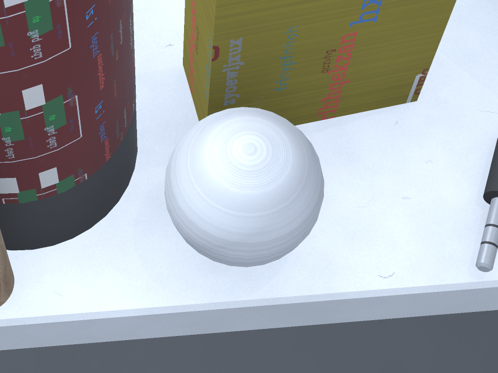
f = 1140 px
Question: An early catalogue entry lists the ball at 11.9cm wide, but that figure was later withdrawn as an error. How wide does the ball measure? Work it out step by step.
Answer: Depth ≈ 39.4 cm
Edge pixels: (164, 187), (323, 187)
Apparent size = 323 − 164 = 159 px
True size = depth × apparent size / focal length = 39.4 × 159 / 1140 = 5.5 cm
